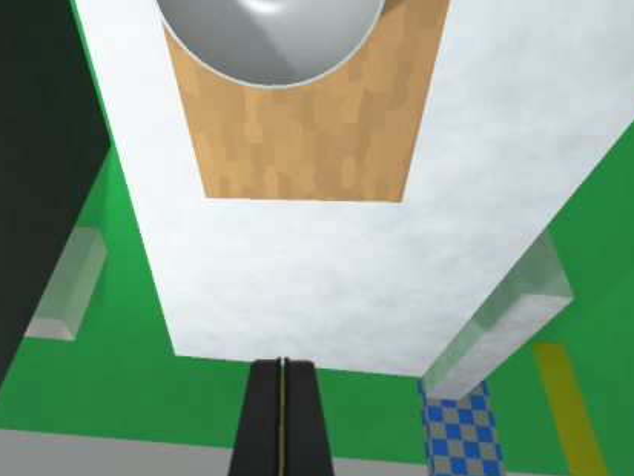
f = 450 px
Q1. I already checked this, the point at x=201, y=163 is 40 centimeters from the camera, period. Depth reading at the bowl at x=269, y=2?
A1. 28.6 centimeters

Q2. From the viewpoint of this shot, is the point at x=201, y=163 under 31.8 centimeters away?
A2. no

